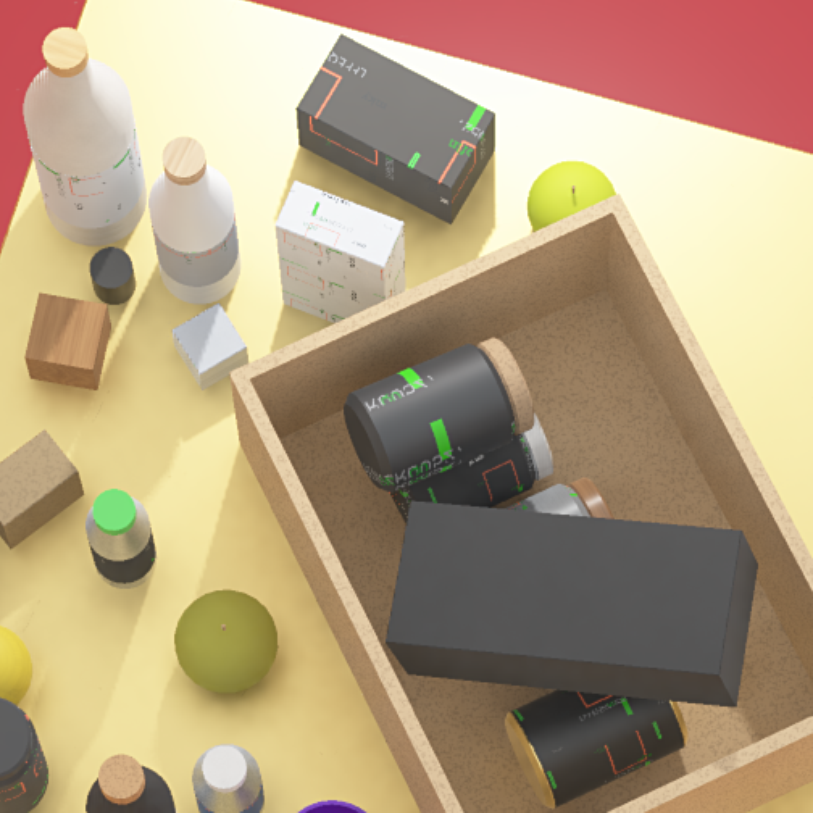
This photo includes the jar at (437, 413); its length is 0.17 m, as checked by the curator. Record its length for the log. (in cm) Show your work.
Actual span ≈ 17.0 cm (given)
No estimate is needed, so the answer is 17.0 cm.
